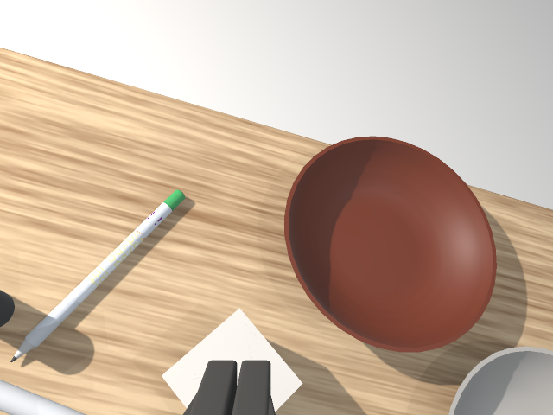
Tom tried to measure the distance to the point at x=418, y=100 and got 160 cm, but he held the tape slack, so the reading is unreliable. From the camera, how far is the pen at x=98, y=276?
Looks like 27.4 cm.

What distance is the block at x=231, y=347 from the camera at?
The depth is 23.2 cm.

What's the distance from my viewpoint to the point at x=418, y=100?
Looks like 124.2 cm.

